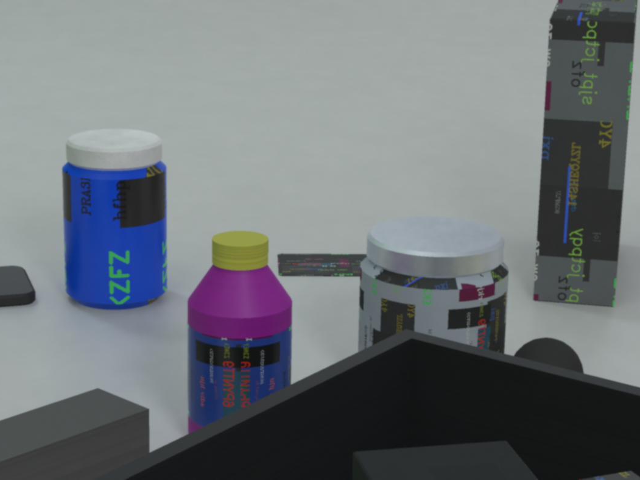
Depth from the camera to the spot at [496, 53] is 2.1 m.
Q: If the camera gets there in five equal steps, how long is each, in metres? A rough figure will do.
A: 0.42 m.
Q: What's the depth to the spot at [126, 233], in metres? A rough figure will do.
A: 1.07 m.
